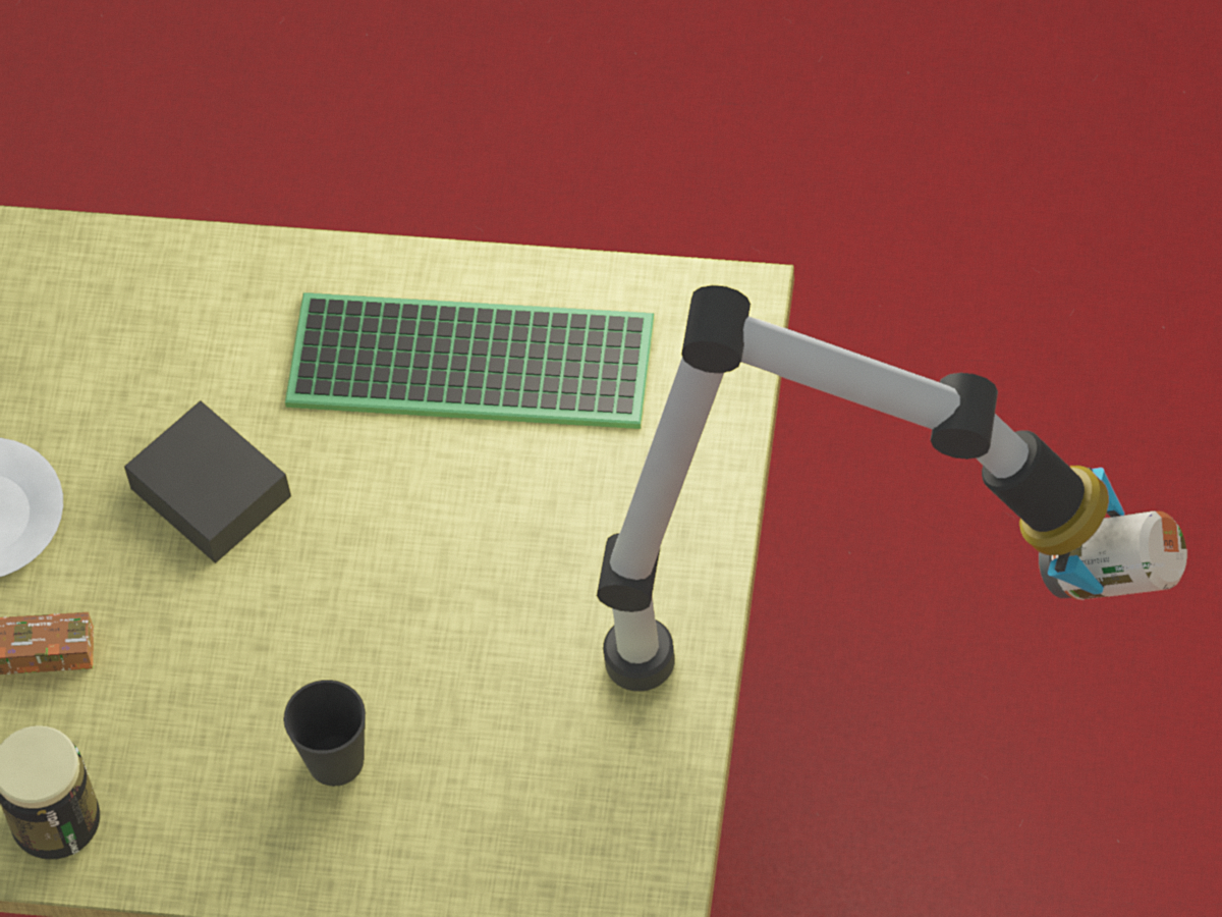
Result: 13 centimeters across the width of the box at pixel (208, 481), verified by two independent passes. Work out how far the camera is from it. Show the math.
Real size ≈ 13.0 cm (given)
Edges: (158, 437), (258, 525)
Size in the image = √((258 - 158)² + (525 - 437)²) = 133 px
Focal length ≈ 4880 px
Depth = focal length × real size / size in the image = 4880 × 13.0 / 133 = 477.0 cm
